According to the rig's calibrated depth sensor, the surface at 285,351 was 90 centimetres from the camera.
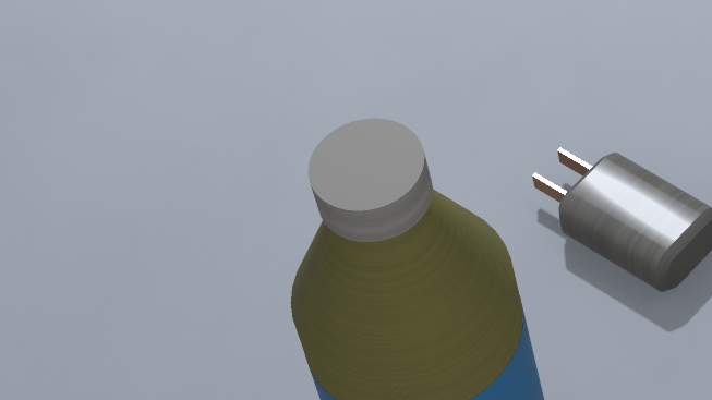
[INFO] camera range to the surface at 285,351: 90 centimetres
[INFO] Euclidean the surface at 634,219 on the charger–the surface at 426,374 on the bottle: 16.9 centimetres
